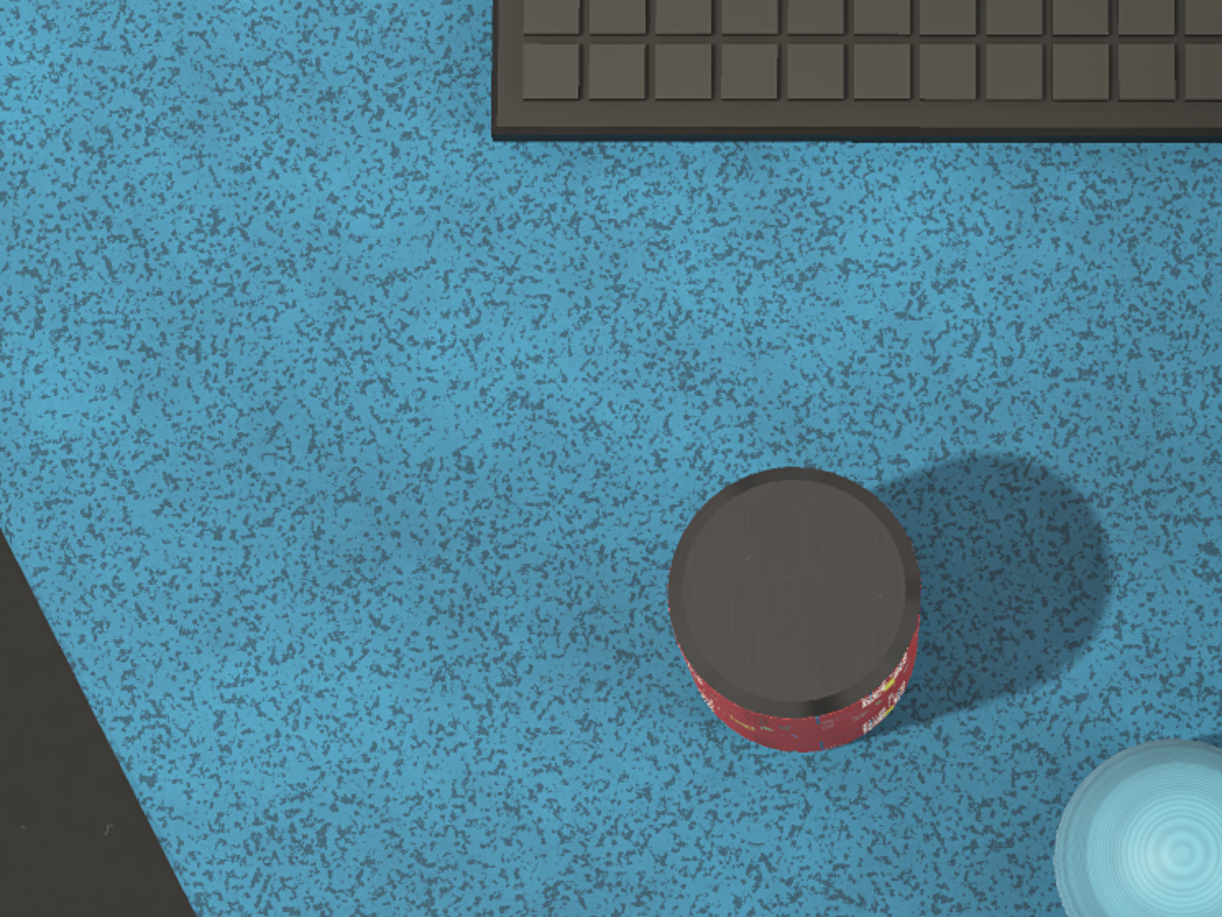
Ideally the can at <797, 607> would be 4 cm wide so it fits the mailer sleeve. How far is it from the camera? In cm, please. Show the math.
True size ~ 6.5 cm
Opposite edges: (669, 609), (918, 609)
Size in the image = 918 - 669 = 249 px
Focal length ~ 4480 px
Distance from the camera = focal length * true size / size in the image = 4480 * 6.5 / 249 = 116.9 cm
